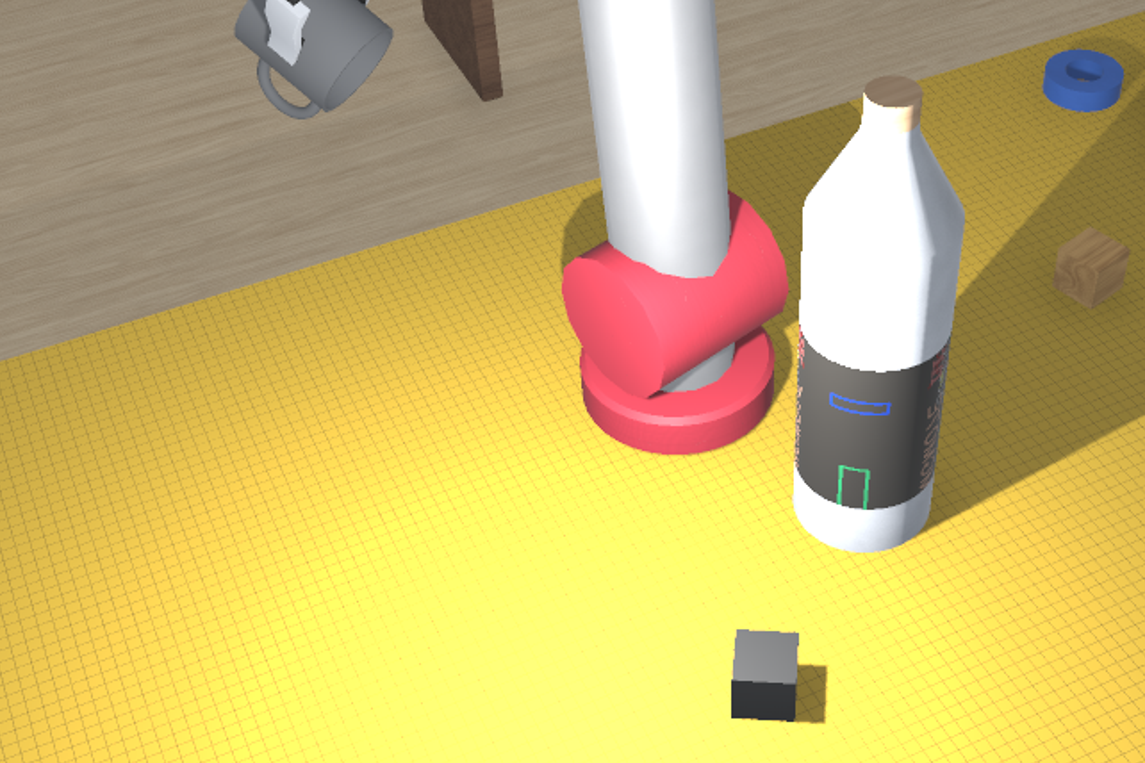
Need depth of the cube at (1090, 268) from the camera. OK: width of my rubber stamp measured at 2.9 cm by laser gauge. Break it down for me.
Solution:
True span ≈ 5.3 cm
Opposite edges: (1059, 248), (1120, 285)
Span in the image = √((1120 - 1059)² + (285 - 248)²) = 71 px
Focal length ≈ 1700 px
Depth = focal length × true span / span in the image = 1700 × 5.3 / 71 = 126.9 cm
